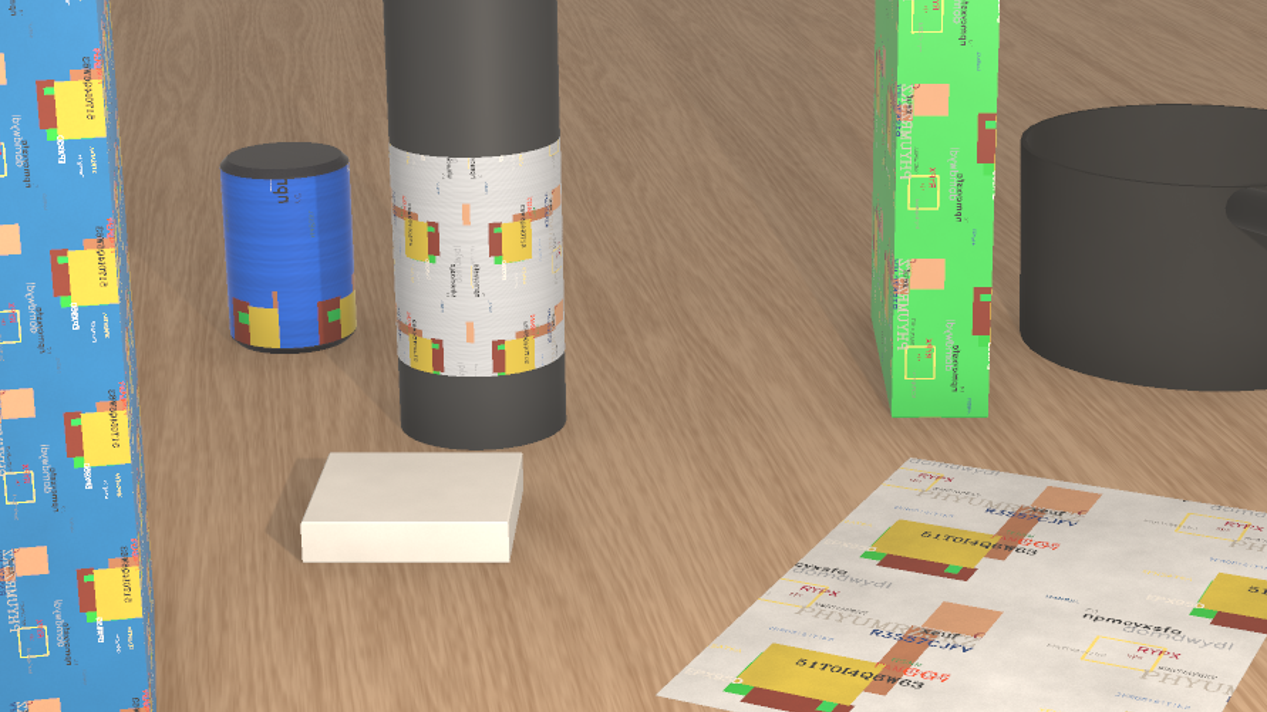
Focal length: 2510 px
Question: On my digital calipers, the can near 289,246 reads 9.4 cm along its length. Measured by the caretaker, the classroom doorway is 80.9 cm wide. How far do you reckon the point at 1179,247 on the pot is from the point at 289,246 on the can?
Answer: ~37.8 cm

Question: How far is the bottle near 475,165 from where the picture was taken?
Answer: ~95.6 cm

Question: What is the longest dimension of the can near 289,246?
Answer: 9.4 cm

